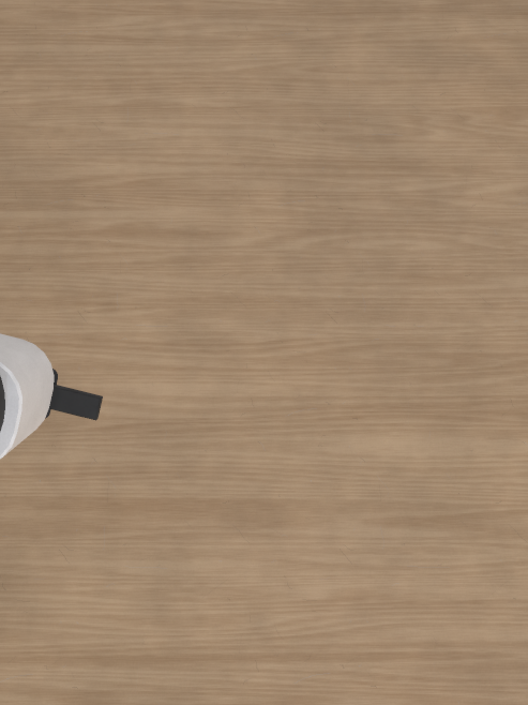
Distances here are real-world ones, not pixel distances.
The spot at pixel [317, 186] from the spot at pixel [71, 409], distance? Roughly 37.1 cm in a straight line.
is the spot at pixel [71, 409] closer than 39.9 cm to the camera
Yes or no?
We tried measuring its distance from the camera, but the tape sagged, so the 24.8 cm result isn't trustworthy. no
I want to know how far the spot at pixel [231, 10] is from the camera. Estimated at 93.8 cm.
